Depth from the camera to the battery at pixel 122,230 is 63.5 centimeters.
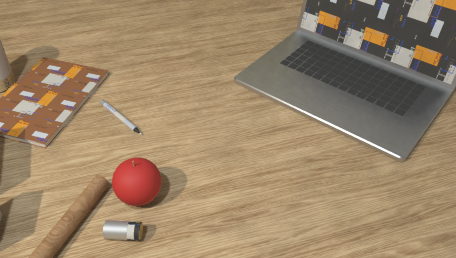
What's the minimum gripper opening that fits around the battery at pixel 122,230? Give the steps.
Depth ≈ 63.5 cm (your figure)
Edge pixels: (122, 240), (123, 221)
Size in the image = √((123 - 122)² + (240 - 221)²) = 19 px
Focal length ≈ 460 px
True size = depth × size in the image / focal length = 63.5 × 19 / 460 = 2.6 cm
